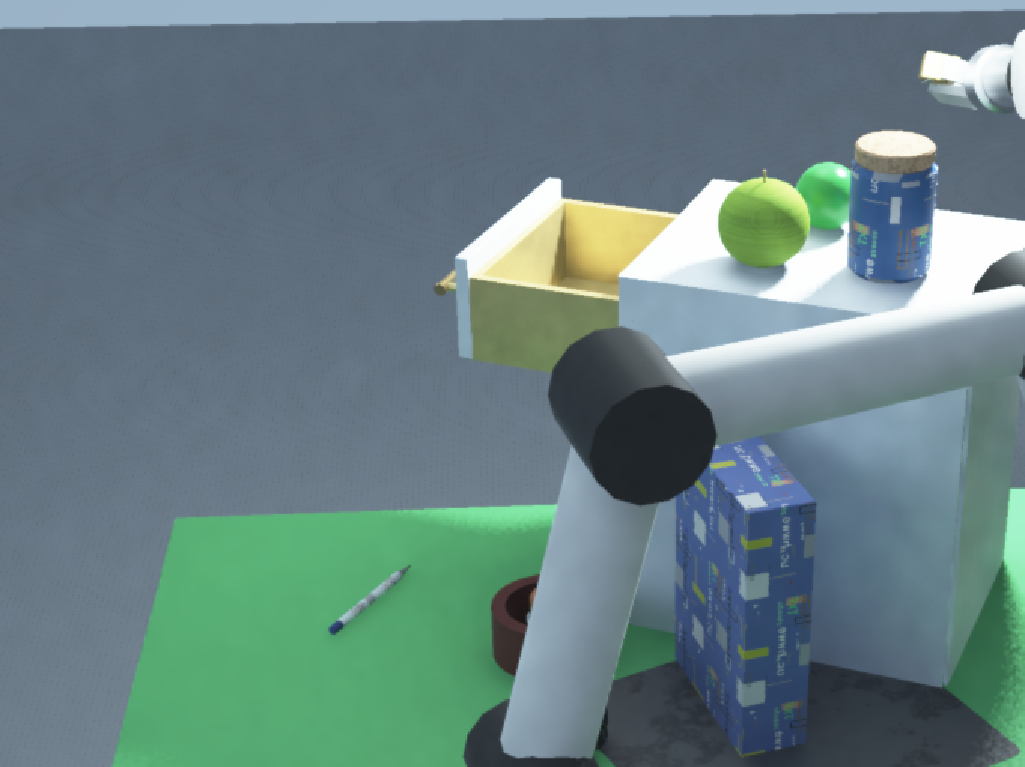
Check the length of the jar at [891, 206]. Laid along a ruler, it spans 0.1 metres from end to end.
0.1 metres

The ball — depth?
Around 1.46 metres

